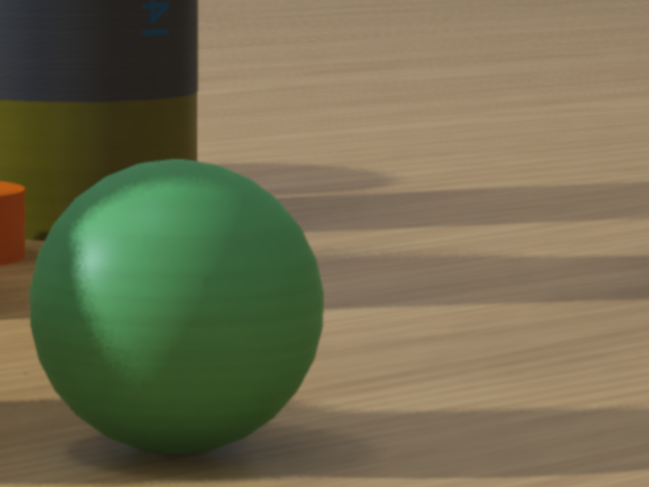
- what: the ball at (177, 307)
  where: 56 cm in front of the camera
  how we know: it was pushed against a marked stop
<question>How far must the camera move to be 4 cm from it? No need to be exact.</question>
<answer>52 cm</answer>
